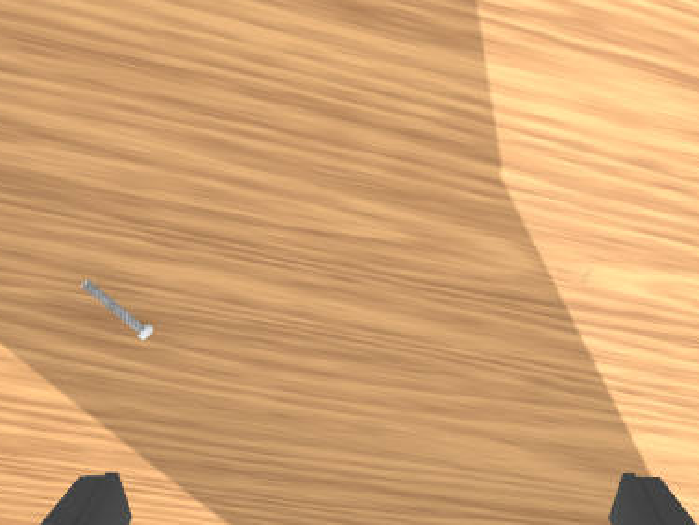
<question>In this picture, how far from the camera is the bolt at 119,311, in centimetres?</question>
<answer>Around 16.6 cm</answer>
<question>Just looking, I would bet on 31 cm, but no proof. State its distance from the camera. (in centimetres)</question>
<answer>Around 16.6 cm</answer>
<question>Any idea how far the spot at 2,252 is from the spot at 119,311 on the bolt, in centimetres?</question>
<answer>Around 3.4 cm</answer>
